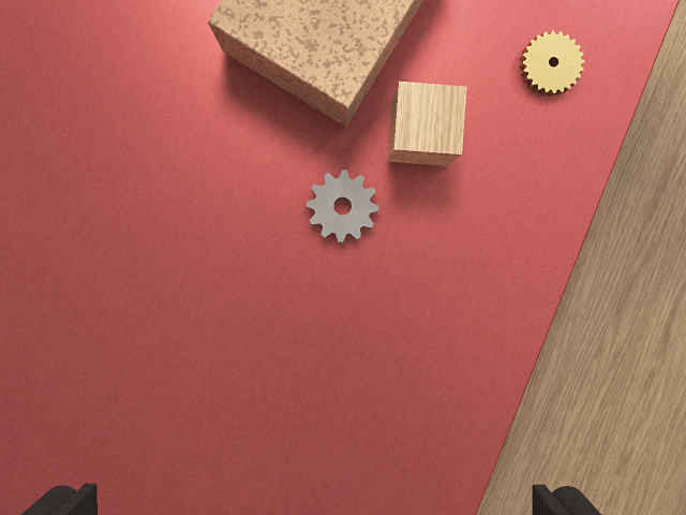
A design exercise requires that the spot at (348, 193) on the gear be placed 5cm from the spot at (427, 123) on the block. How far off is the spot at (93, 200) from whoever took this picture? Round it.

About 43cm.

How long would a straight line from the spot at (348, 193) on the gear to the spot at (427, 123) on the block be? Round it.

About 8cm.

